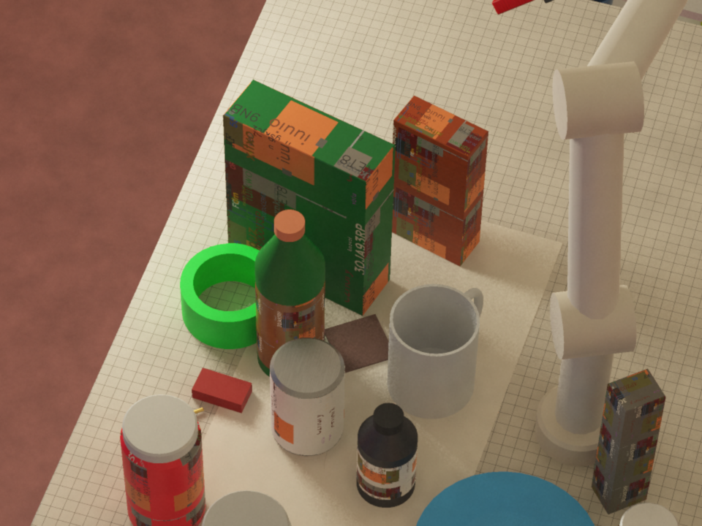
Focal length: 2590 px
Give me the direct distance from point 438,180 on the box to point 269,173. 0.18 m
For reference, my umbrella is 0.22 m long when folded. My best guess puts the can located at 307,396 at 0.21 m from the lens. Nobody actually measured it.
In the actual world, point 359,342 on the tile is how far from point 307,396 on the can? 0.18 m
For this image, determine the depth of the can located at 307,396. 2.53 m
